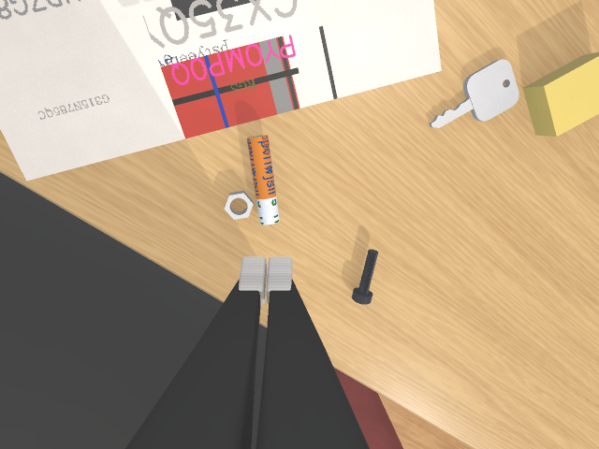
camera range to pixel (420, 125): 19 centimeters
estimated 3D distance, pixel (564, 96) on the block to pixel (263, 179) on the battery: 16 centimeters
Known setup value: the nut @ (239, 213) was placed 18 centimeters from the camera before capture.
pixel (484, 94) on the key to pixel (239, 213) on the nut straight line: 14 centimeters
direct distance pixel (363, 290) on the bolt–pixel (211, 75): 13 centimeters
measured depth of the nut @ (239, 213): 18 centimeters
